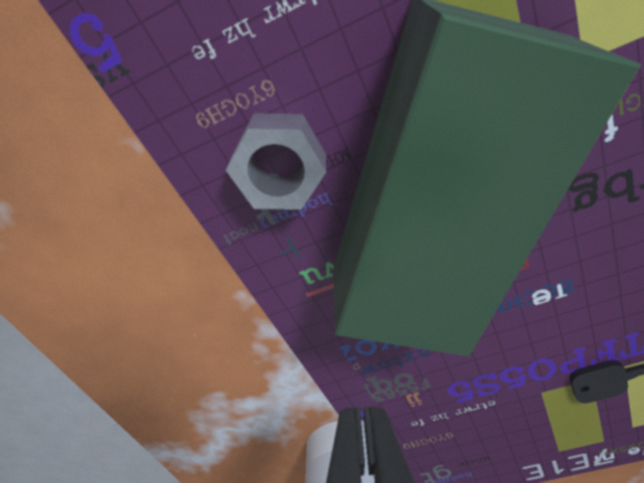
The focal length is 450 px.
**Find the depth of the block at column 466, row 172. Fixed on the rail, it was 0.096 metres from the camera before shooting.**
0.096 metres

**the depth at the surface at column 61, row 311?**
approx. 0.162 metres

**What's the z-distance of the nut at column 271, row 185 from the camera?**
approx. 0.126 metres

